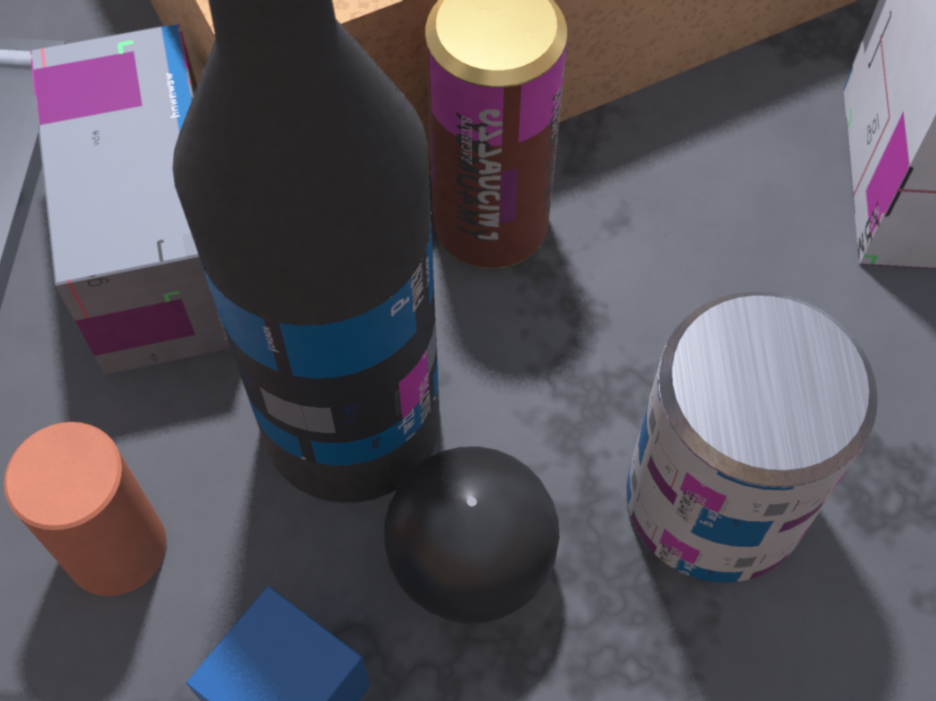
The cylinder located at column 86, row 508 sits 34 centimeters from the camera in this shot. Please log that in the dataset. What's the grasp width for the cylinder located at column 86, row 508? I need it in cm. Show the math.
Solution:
Distance = 34.0 cm (as stated)
Opposite edges: (44, 547), (130, 472)
Size in the image = √((130 − 44)² + (547 − 472)²) = 114 px
Focal length ≈ 1270 px
Real size = distance × size in the image / focal length = 34.0 × 114 / 1270 = 3.1 cm
